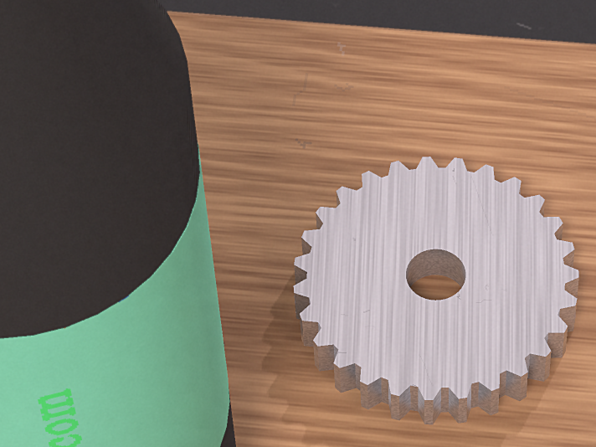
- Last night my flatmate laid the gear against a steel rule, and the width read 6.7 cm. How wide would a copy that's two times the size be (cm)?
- 13.4 cm
